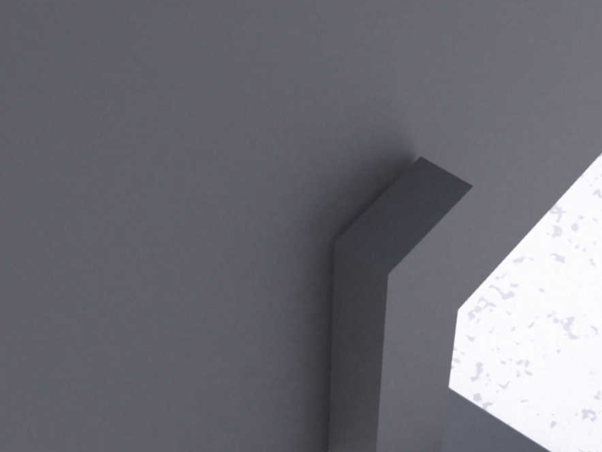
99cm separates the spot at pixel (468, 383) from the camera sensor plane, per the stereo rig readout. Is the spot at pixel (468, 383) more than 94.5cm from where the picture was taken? Yes
